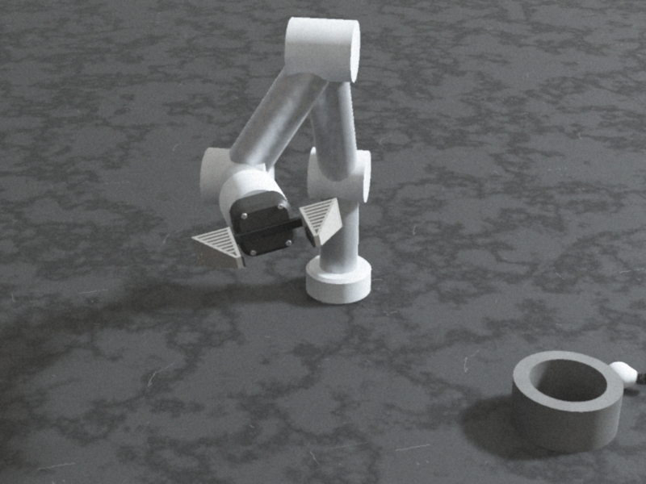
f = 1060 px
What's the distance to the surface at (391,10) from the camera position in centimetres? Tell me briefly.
About 254.7 centimetres from the camera.
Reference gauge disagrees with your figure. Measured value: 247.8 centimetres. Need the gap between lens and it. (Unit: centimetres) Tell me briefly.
You said it's 247.8 centimetres.
